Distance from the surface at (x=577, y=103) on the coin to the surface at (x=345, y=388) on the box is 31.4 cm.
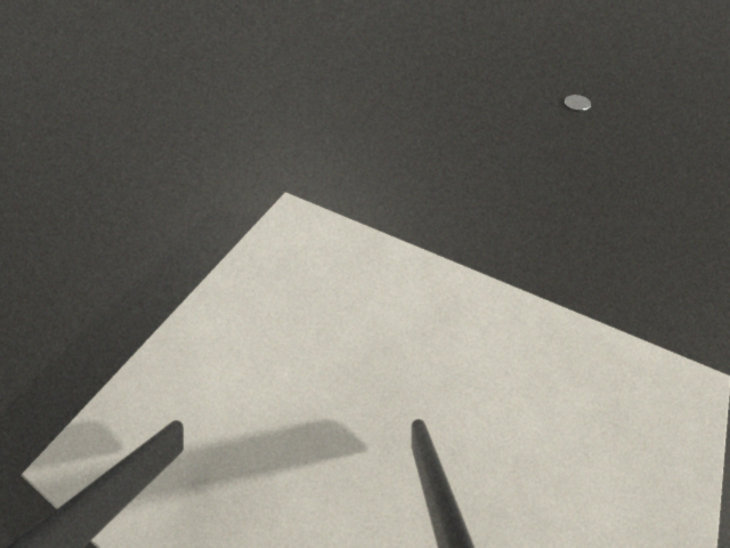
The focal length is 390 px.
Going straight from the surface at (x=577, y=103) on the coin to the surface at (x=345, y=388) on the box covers 31.4 cm.
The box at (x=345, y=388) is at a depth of 17.8 cm.
